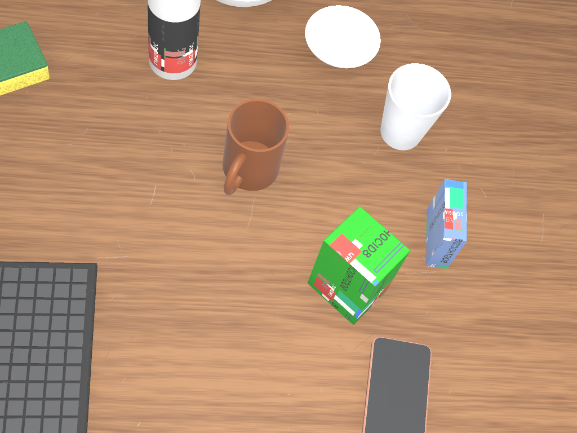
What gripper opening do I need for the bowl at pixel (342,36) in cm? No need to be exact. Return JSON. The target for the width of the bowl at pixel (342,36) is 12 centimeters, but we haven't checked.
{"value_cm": 10}
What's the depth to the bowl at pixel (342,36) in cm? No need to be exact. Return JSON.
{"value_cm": 126}
